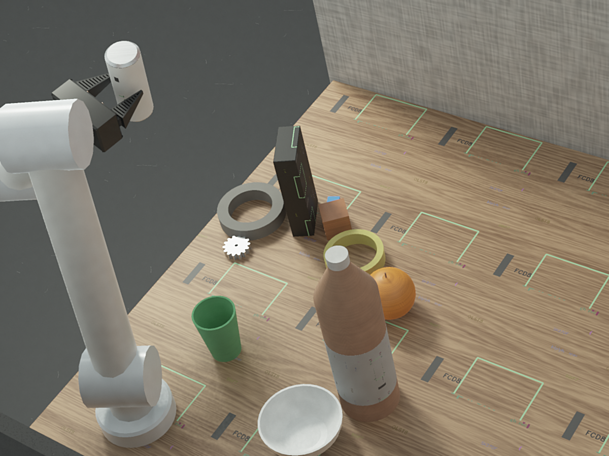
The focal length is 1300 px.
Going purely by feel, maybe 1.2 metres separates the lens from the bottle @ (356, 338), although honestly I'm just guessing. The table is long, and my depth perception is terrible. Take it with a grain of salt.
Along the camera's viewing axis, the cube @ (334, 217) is 2.1 metres out.
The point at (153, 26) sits 4 metres from the camera.
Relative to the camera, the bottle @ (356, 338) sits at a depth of 1.7 metres.
